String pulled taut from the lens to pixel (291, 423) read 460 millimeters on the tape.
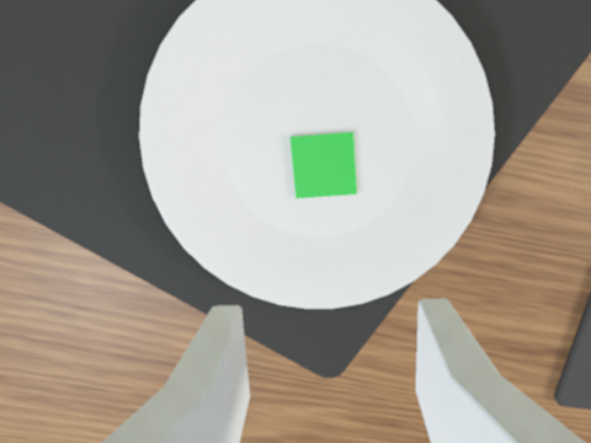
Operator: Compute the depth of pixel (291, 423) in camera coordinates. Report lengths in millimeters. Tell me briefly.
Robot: The stated value is 460 millimeters.
